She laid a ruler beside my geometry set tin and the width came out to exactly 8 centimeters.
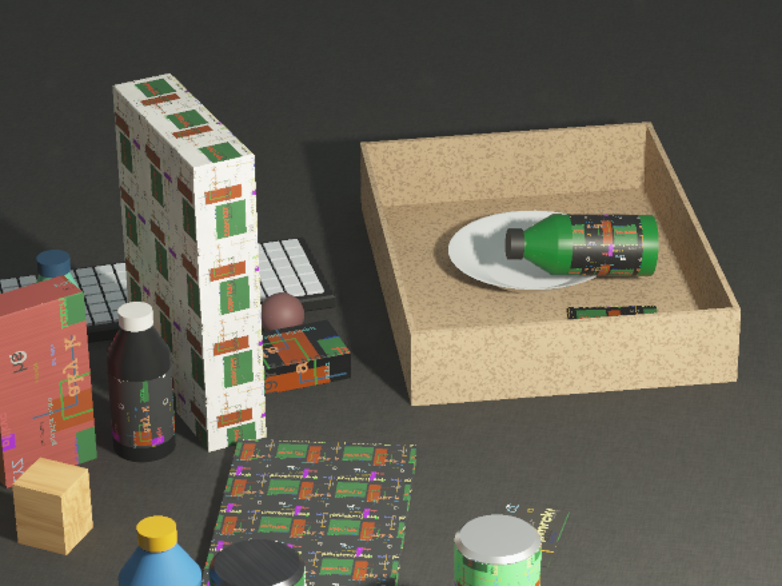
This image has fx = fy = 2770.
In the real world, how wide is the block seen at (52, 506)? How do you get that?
Distance ≈ 234.2 cm
Edges: (15, 509), (90, 503)
Span in pixels = √((90 − 15)² + (509 − 503)²) = 75 px
Actual span = distance × span in pixels ÷ focal length = 234.2 × 75 ÷ 2770 = 6.3 cm
